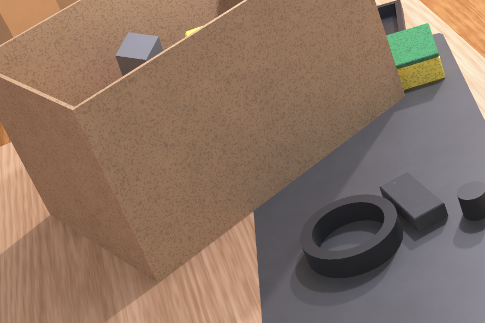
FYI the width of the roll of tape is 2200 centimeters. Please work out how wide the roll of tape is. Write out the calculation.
2200 centimeters can't be right, so I'll go by the picture.
Depth ≈ 106.8 cm
Edges: (304, 254), (398, 218)
Size in pixels = sqrt((398 - 304)^2 + (254 - 218)^2) = 101 px
Focal length ≈ 1090 px
Physical size = depth * size in pixels / focal length = 106.8 * 101 / 1090 = 9.9 cm
